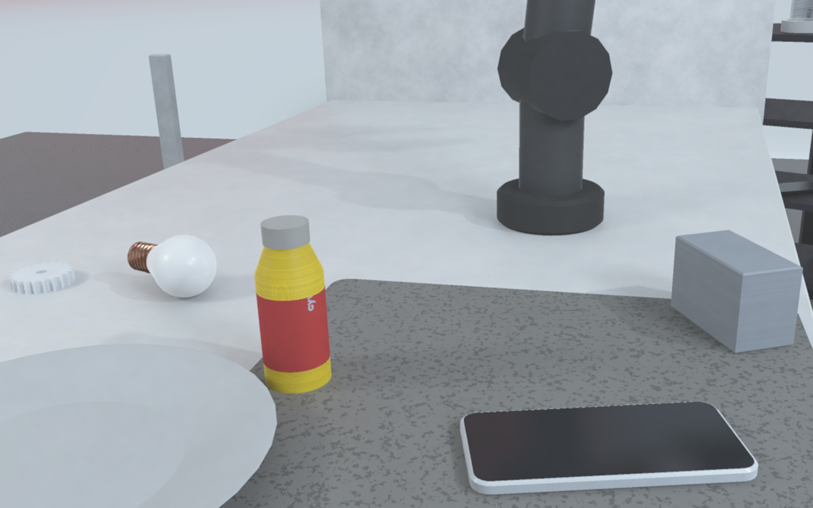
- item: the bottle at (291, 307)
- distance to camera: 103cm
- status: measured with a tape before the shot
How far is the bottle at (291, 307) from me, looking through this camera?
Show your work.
Depth ≈ 103.0 cm (given)
There's nothing to calculate: the depth is 103.0 cm.
